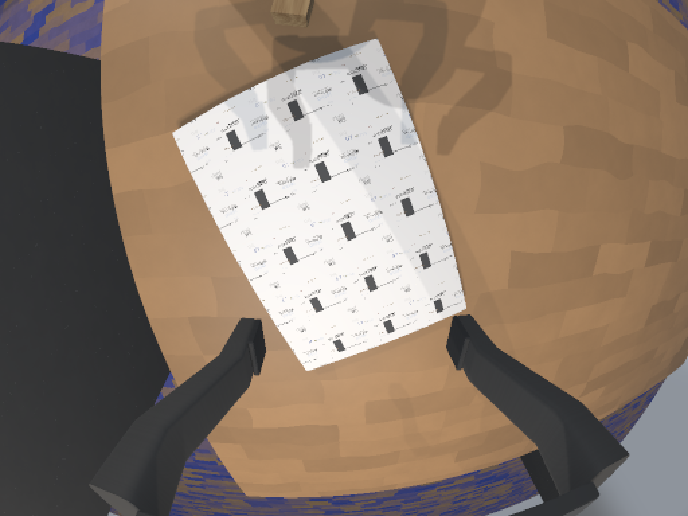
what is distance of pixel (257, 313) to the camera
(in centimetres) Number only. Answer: 27
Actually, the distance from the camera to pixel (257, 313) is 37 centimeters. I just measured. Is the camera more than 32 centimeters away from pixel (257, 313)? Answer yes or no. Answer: yes
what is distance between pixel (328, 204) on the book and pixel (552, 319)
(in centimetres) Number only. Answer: 42
